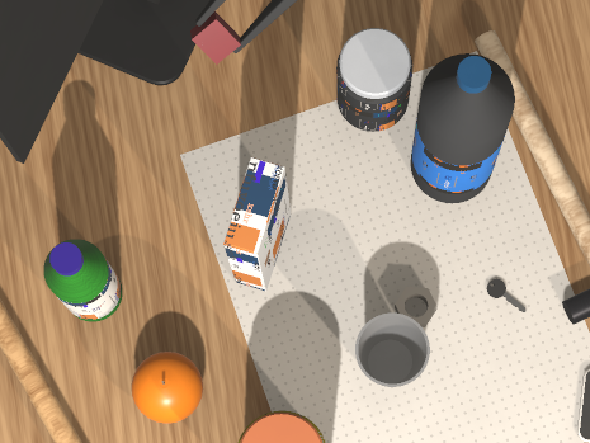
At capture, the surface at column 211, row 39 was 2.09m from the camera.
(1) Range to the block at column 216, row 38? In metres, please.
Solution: 2.09
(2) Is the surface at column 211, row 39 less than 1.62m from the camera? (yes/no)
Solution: No.
